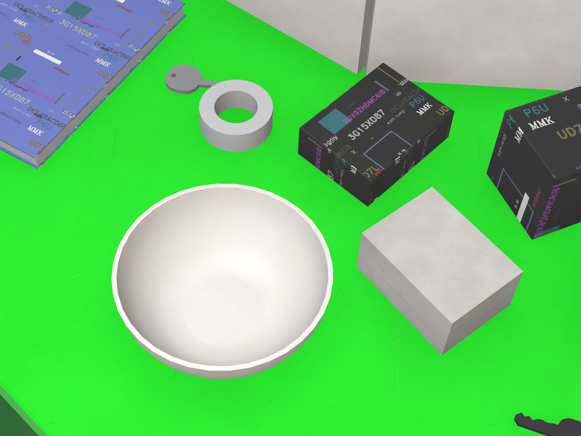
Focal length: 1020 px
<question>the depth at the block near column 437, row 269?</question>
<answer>Measured from the camera, the block near column 437, row 269 is 647 mm away.</answer>
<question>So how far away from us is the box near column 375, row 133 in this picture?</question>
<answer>The z-distance from the camera to the box near column 375, row 133 is 725 mm.</answer>
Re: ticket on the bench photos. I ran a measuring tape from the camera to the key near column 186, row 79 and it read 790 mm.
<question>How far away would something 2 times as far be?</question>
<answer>That comes to 1580 mm.</answer>
